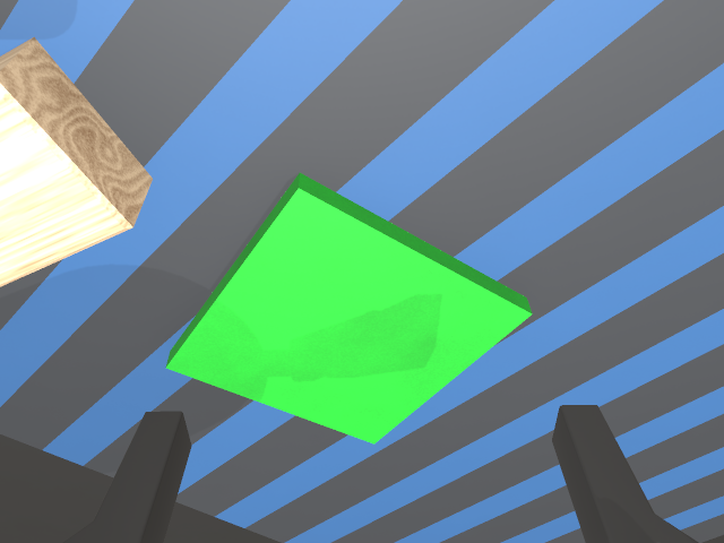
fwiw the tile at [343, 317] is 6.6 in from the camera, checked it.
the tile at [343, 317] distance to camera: 6.6 in
